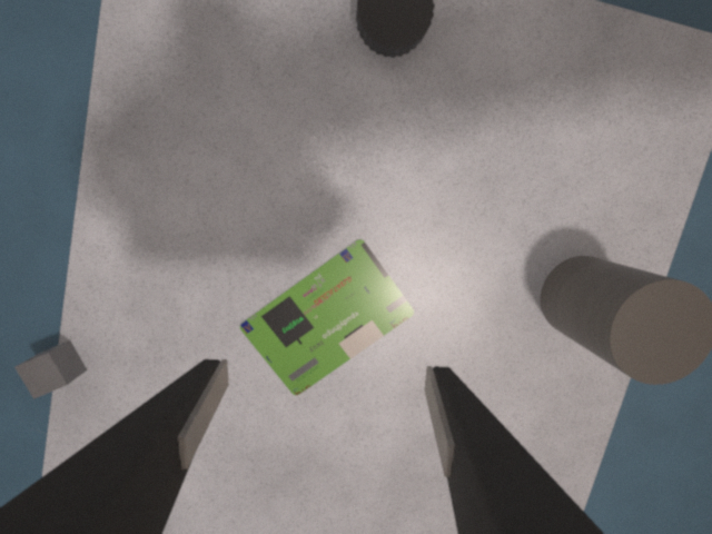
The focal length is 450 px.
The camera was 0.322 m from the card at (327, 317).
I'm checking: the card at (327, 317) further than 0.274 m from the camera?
yes
